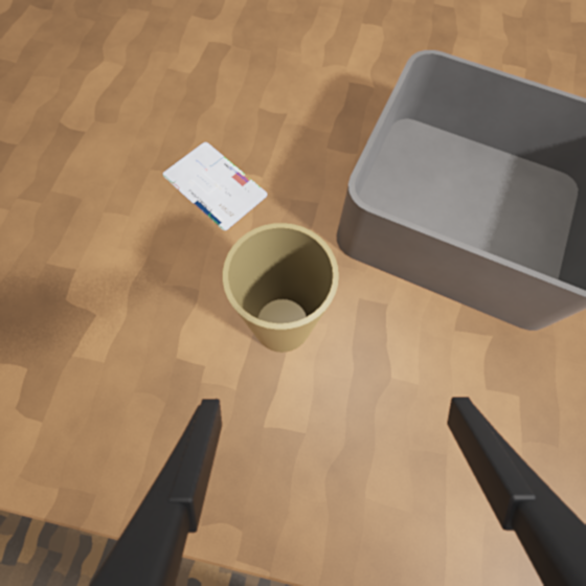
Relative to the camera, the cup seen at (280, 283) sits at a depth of 29 centimeters.
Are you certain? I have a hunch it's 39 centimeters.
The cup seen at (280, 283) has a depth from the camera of 29 centimeters.
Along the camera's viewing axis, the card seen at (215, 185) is 36 centimeters out.
